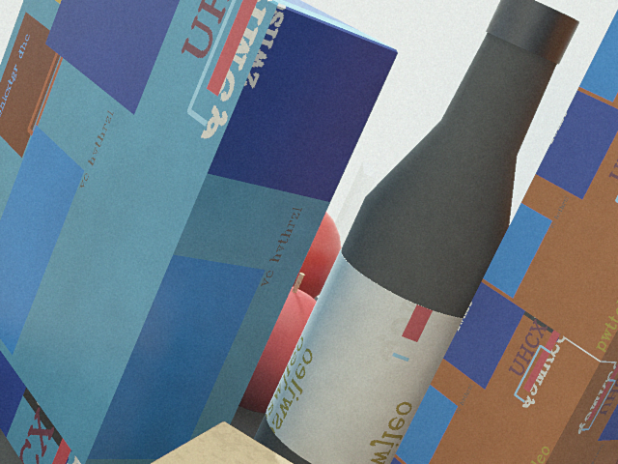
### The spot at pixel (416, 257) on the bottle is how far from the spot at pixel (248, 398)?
15.5 cm

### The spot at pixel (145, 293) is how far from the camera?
36.3 cm

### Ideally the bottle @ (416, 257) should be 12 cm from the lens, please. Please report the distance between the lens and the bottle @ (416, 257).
39.2 cm

